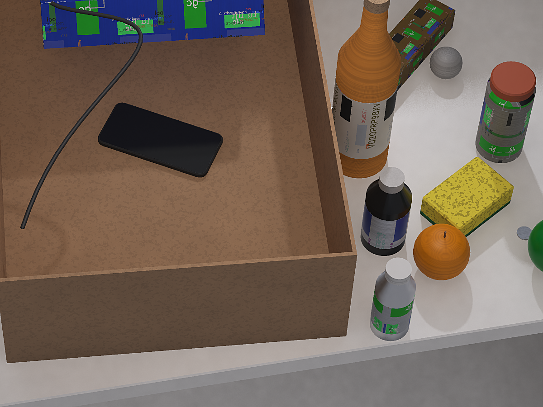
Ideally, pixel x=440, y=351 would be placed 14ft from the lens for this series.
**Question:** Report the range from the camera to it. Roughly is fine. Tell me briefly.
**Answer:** About 10ft.

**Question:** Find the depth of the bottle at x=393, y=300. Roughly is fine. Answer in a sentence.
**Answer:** The bottle at x=393, y=300 sits about 7ft away.

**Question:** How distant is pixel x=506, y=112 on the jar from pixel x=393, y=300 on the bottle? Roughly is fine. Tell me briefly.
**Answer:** Around 1ft.

